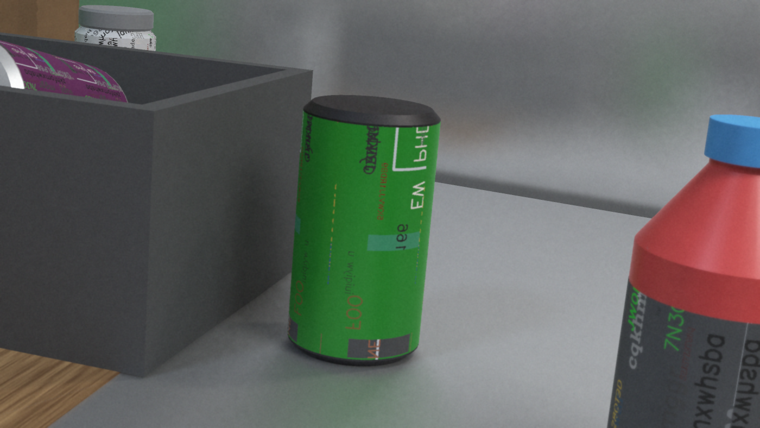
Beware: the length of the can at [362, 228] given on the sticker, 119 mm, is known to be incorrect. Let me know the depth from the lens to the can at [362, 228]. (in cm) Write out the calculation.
Physical size ~ 13.0 cm
Edge pixels: (348, 365), (373, 96)
Apparent size = sqrt((373 - 348)**2 + (365 - 96)**2) = 270 px
Focal length ~ 1140 px
Distance from the camera = focal length * physical size / apparent size = 1140 * 13.0 / 270 = 54.9 cm
